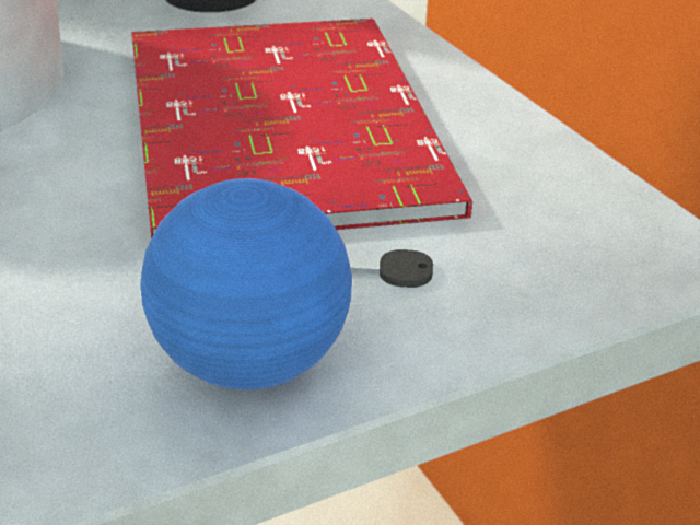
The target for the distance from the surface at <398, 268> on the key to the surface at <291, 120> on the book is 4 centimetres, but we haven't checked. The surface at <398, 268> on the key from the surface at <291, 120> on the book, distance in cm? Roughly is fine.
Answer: 12
